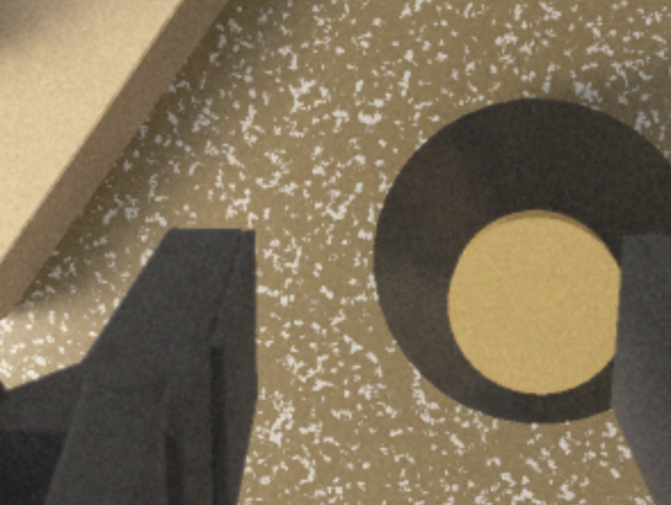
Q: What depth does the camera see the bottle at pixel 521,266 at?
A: 20.5cm
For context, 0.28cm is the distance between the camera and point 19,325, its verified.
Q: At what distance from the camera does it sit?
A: It looks closer to 41.1cm, so I'd double-check that 0.28cm.
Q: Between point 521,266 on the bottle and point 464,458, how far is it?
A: 19.8cm
